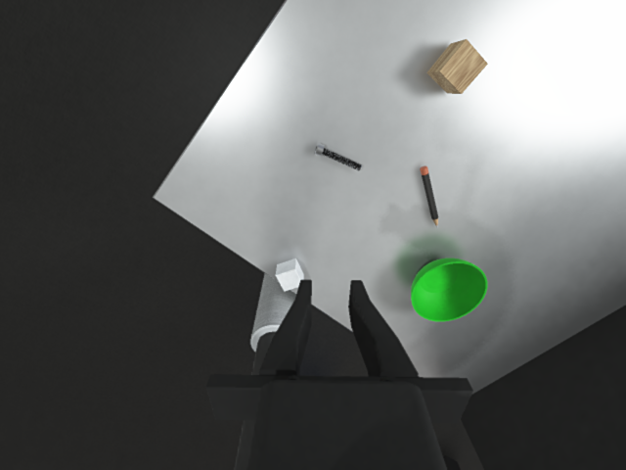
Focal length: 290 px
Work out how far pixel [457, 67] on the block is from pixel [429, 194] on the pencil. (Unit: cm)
16.1
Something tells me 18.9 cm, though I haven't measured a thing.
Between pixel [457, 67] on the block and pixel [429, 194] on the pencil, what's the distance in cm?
16.1
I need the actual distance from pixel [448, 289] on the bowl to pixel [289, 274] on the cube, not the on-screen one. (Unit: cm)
28.2
